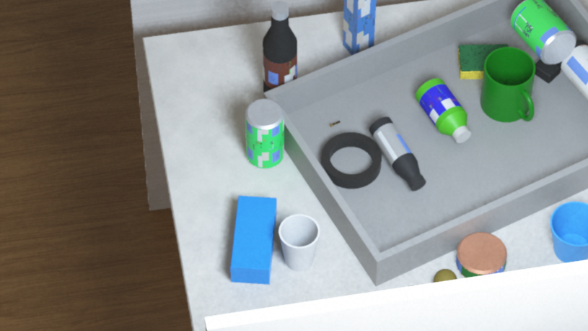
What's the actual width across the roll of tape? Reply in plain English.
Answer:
roughly 0.1 m
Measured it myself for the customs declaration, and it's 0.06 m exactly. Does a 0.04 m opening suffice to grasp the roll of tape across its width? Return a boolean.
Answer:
false
